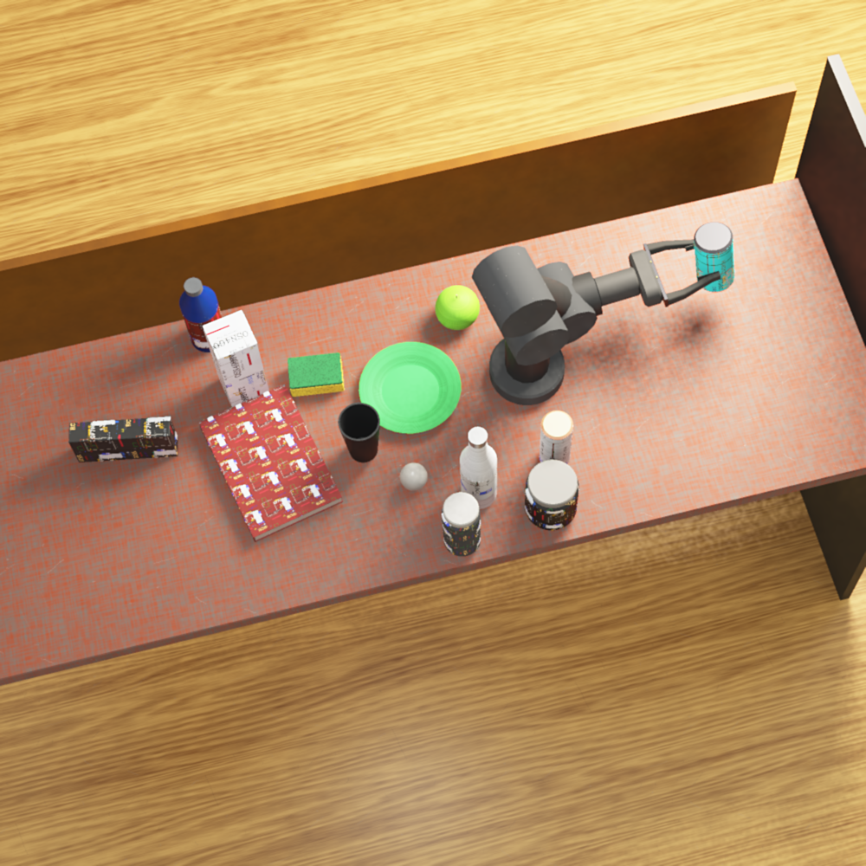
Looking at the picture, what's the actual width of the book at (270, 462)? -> 0.16 m.
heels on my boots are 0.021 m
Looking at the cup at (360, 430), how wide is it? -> 0.06 m.
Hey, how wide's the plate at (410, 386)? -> 0.16 m.
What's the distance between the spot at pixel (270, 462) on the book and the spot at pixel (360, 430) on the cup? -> 0.16 m.
